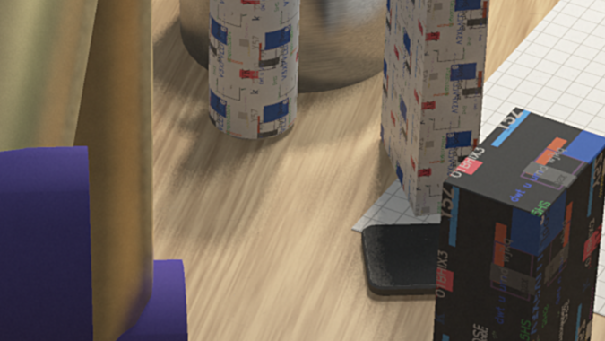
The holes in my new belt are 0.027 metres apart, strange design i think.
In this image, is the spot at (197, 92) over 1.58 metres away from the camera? yep
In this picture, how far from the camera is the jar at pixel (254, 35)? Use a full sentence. The camera sees the jar at pixel (254, 35) at a depth of 2.08 metres.
